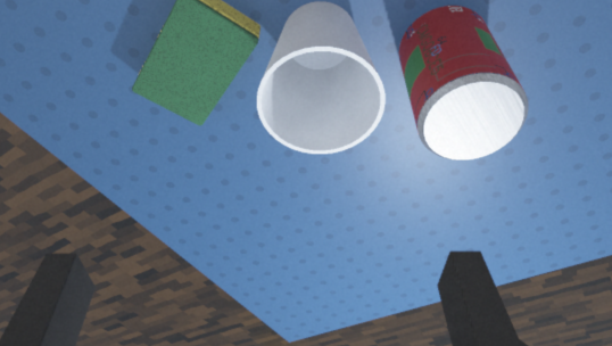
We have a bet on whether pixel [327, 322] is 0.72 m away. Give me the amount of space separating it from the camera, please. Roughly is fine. about 0.73 m
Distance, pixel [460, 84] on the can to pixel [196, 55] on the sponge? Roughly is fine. about 0.21 m
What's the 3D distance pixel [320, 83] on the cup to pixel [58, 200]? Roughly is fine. about 1.67 m
